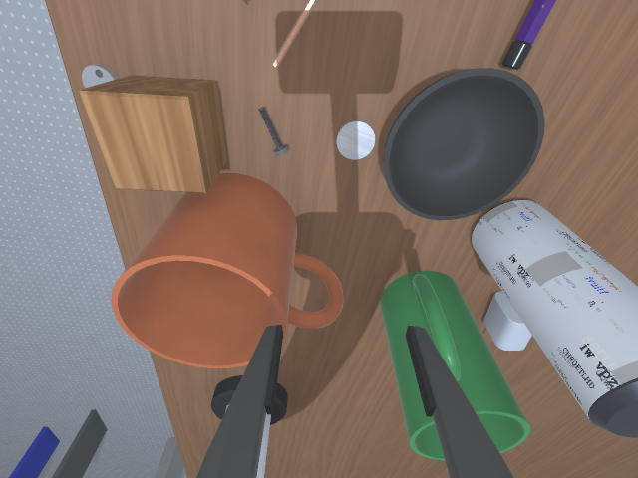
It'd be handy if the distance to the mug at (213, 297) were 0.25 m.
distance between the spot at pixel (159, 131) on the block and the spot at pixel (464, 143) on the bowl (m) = 0.172
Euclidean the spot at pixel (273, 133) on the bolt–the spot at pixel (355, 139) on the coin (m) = 0.051
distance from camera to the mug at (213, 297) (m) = 0.224
